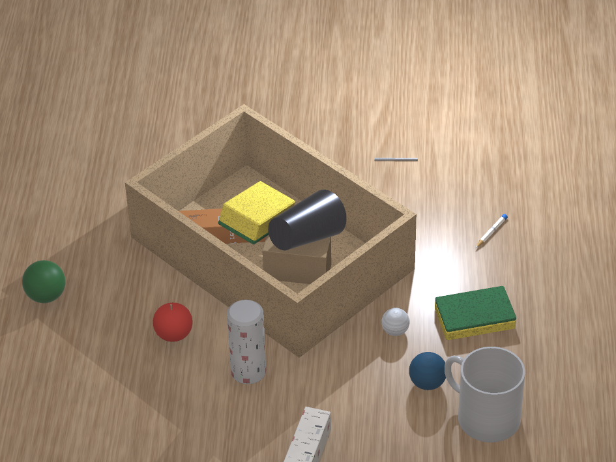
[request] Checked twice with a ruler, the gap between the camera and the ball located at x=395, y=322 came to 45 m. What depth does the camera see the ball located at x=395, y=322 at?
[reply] About 2.92 m, going by the photo. Is 45 m a typo?
